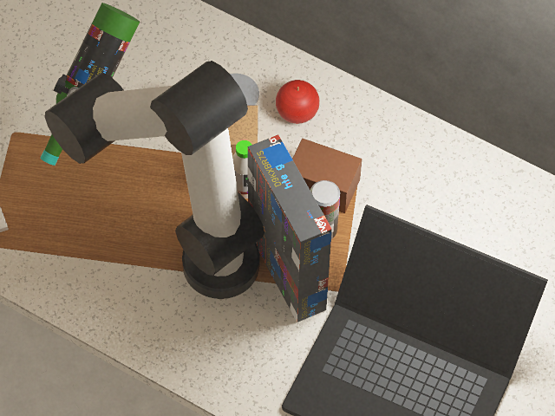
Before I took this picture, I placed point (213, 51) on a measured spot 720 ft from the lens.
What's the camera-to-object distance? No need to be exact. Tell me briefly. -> That 720 ft doesn't fit this picture. I'd estimate 12 ft.
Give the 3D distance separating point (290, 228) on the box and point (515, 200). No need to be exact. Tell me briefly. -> Around 2 ft.
